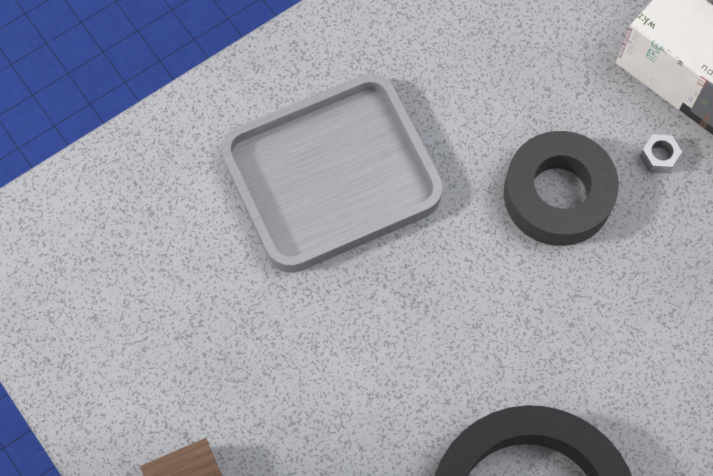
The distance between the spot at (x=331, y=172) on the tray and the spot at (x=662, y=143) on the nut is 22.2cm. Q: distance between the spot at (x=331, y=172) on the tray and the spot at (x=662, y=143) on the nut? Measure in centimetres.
It comes to 22.2cm.
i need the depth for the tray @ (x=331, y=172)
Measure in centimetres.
The camera is 97.2cm from the tray @ (x=331, y=172).
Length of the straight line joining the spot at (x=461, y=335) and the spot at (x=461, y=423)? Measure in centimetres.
5.7cm
